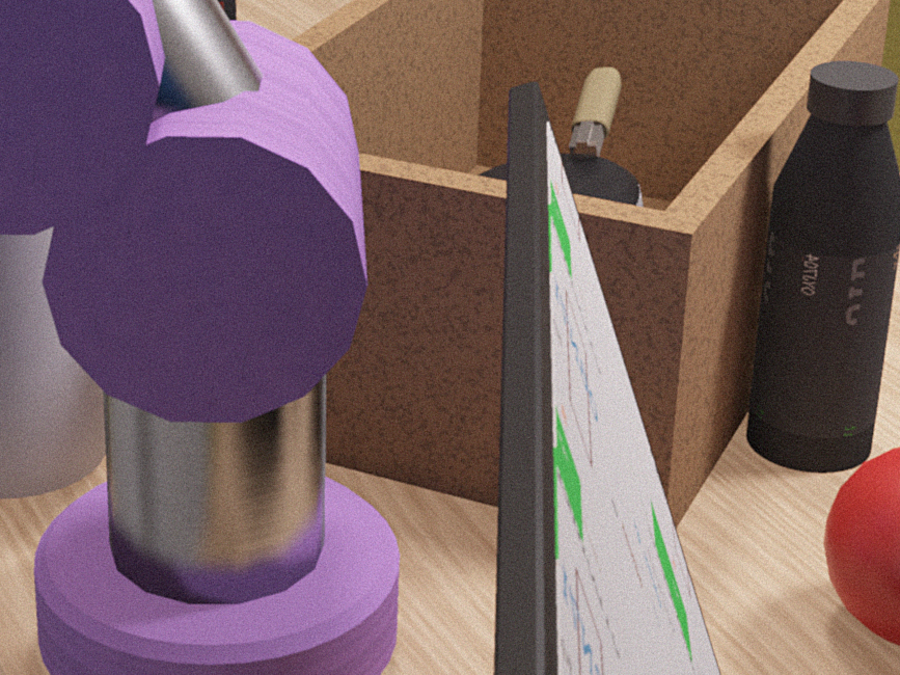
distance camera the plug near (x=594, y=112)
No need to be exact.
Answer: 88 cm
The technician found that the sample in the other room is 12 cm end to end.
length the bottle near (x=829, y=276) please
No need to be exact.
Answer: 15 cm
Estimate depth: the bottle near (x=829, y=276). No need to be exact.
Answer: 73 cm
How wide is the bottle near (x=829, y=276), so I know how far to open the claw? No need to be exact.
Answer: 5 cm
